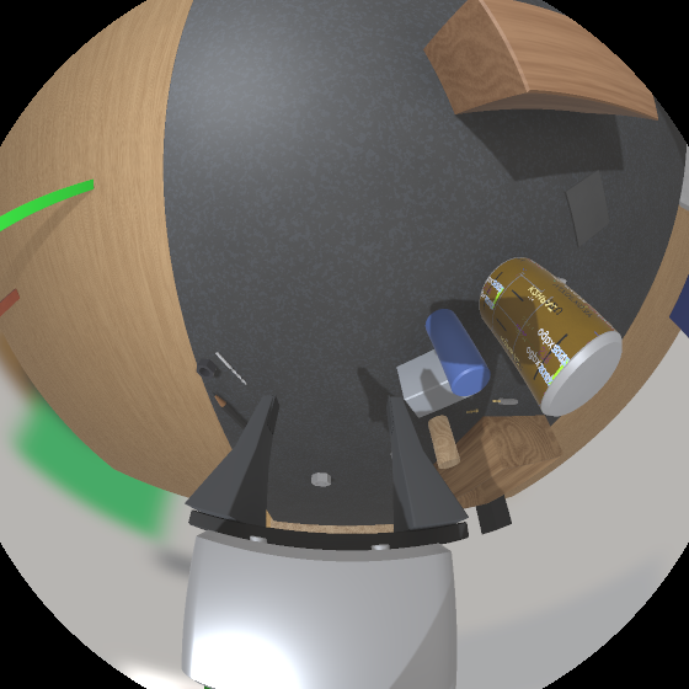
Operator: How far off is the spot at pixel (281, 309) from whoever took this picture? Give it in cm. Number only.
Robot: 19
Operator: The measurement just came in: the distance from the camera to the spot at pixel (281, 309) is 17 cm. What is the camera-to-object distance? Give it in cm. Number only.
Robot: 17
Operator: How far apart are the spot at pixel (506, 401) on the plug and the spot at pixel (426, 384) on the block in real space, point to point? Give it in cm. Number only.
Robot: 15
